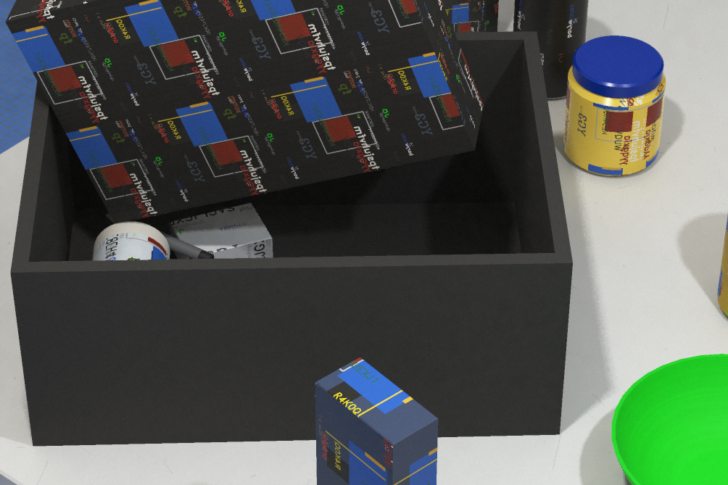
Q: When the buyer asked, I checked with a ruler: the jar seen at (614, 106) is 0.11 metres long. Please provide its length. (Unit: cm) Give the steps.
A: True size ≈ 11.0 cm (from the question)
So the length is 11.0 cm.
